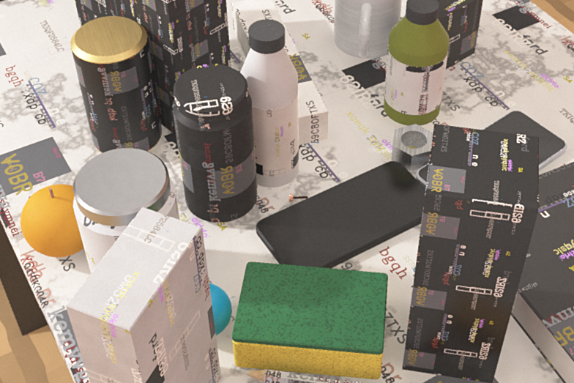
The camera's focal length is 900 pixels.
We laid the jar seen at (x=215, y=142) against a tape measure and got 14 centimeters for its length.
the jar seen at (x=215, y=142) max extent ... 14 centimeters
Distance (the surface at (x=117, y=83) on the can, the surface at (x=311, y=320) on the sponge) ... 27.5 centimeters
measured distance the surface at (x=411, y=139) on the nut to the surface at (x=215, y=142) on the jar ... 22.2 centimeters
